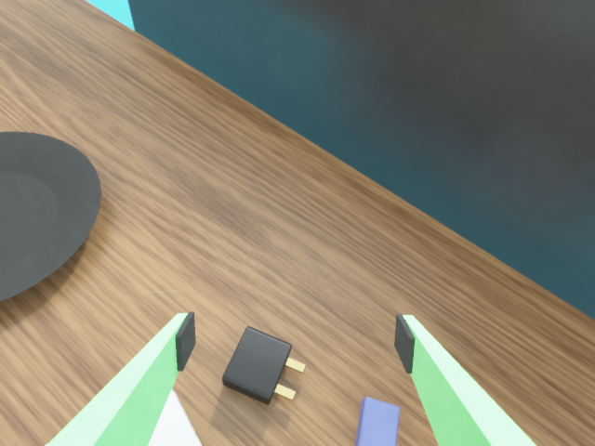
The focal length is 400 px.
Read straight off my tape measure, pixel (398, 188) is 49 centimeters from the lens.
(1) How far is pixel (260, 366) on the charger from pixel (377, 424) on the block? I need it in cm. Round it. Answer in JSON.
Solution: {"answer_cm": 7}
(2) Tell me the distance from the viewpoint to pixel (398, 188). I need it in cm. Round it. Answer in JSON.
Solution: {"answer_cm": 49}
